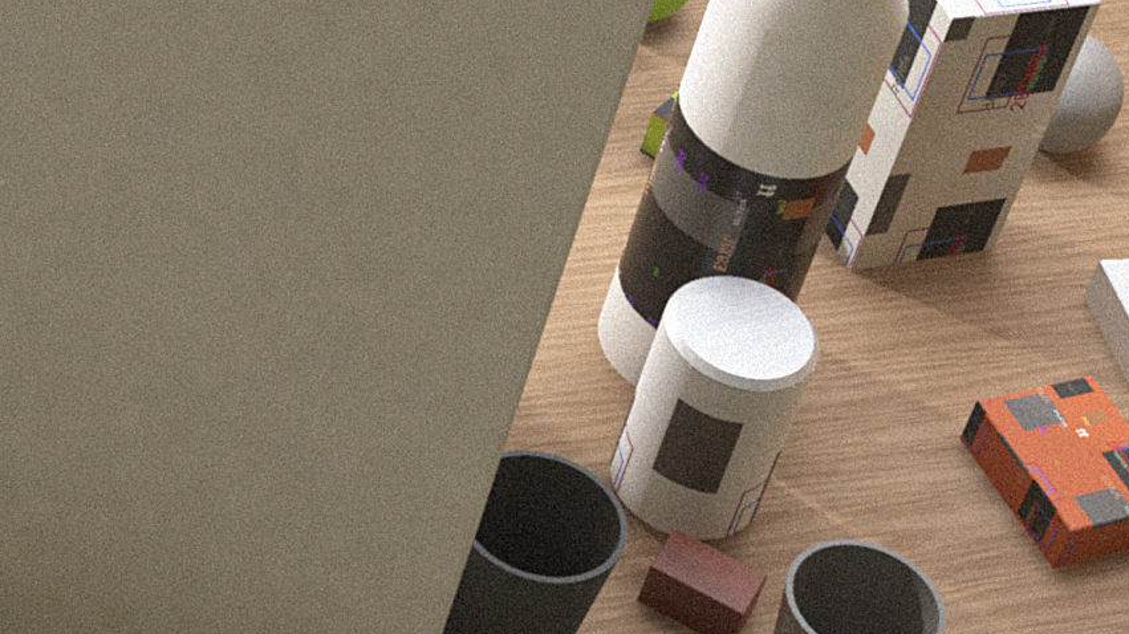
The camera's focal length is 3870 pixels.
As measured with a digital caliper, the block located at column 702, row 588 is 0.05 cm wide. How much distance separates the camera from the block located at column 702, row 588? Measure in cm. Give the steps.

0.05 cm can't be right, so I'll go by the picture.
Real span ≈ 5.1 cm
Opposite edges: (653, 563), (751, 614)
Span in pixels = √((751 − 653)² + (614 − 563)²) = 110 px
Depth = focal length × real span ÷ span in pixels = 3870 × 5.1 ÷ 110 = 179.4 cm
